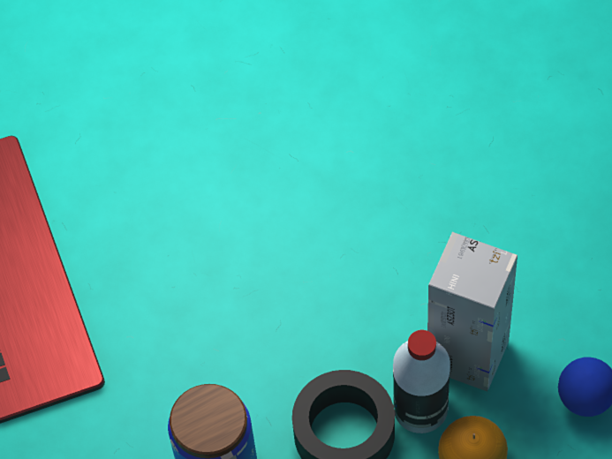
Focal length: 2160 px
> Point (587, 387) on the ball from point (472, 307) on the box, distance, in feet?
0.6 ft
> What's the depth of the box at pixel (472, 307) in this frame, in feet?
7.4 ft
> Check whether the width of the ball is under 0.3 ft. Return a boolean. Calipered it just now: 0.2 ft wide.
true
